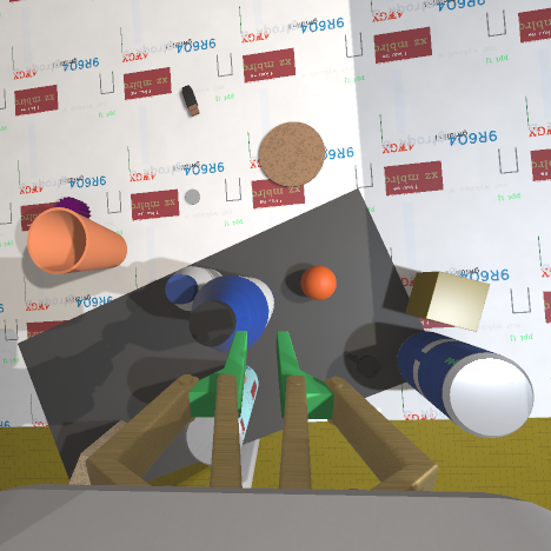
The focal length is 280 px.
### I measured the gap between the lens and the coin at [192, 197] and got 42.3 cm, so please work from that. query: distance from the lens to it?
42.3 cm

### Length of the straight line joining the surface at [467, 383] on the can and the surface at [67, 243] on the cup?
~52 cm

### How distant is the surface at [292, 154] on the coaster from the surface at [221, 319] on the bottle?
~30.7 cm

